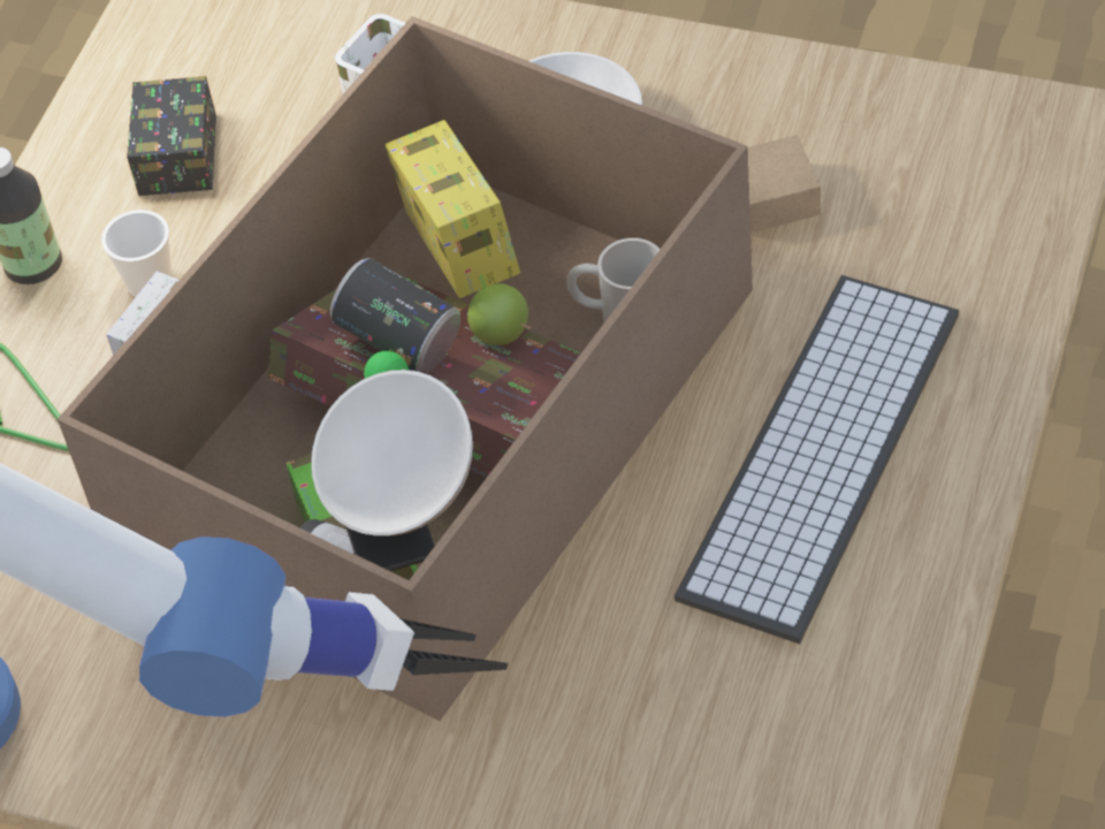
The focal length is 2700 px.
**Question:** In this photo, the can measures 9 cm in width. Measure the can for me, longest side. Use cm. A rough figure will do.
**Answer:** 15 cm end to end.

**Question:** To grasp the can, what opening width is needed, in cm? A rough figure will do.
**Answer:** Using the given value, 9 cm.

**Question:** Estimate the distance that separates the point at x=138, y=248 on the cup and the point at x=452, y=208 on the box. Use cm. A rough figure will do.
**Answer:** 53 cm

